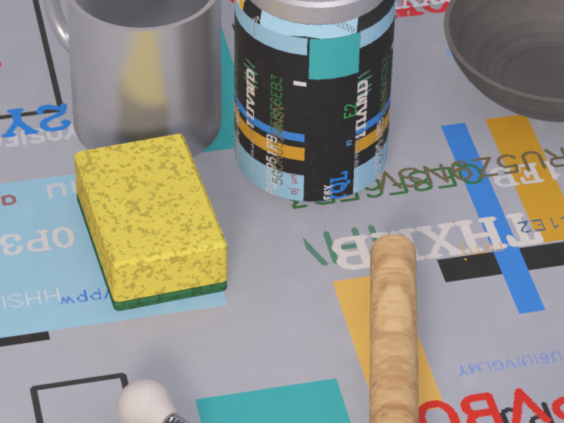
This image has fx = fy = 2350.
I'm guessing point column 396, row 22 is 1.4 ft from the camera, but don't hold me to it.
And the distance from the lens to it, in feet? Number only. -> 4.8
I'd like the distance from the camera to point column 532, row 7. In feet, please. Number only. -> 4.7
